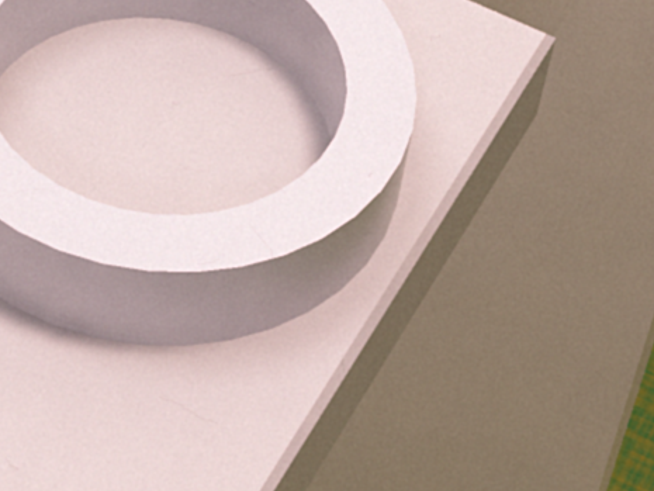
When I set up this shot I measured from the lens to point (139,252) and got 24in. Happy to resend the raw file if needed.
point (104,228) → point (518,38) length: 4.8in
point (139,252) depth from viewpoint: 24in
